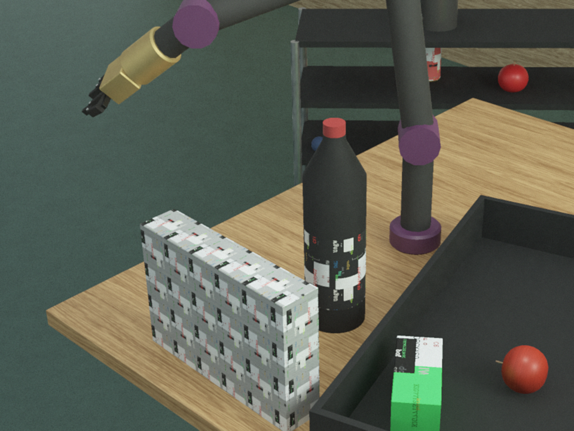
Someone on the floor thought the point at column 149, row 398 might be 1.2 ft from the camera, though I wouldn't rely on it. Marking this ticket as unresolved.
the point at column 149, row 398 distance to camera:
8.2 ft
